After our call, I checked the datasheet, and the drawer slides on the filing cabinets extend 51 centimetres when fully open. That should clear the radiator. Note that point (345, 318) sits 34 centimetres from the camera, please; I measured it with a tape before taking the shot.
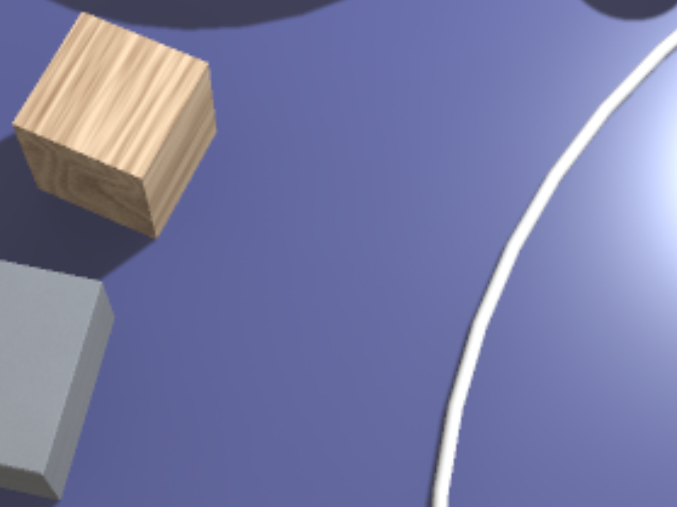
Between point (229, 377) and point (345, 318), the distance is 3 centimetres.
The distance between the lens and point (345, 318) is 34 centimetres.
